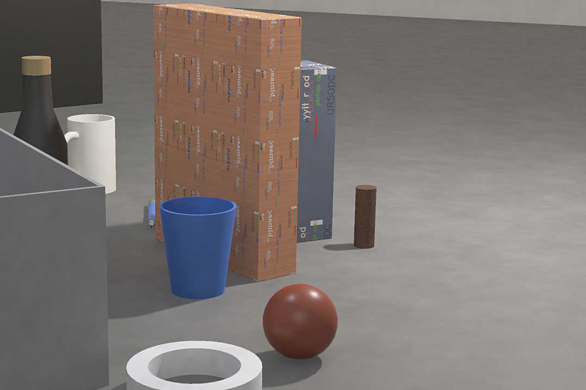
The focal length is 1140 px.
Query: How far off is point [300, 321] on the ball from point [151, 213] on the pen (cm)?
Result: 52
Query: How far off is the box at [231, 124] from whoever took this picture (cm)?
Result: 121.4
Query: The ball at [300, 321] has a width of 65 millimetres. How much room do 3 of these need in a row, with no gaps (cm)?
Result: 19.5
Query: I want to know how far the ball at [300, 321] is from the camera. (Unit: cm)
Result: 96.4
